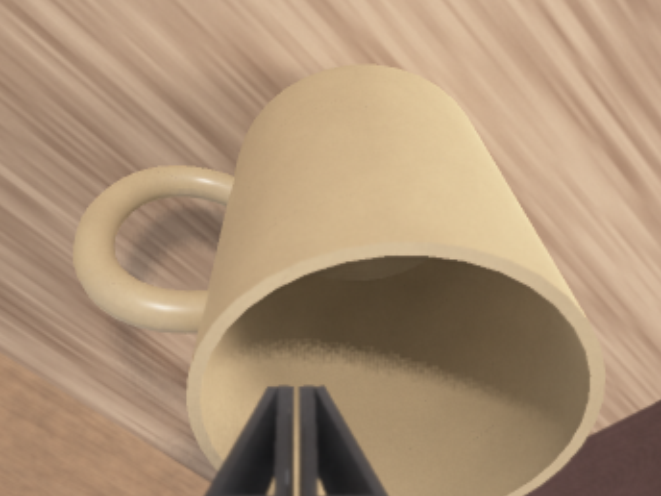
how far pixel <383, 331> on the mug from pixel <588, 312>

9.7 cm

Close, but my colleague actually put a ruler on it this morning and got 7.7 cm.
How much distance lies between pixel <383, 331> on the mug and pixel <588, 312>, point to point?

7.7 cm

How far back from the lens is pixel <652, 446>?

47.8 cm

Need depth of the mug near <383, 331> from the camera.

16.8 cm

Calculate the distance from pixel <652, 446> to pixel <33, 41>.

50.1 cm

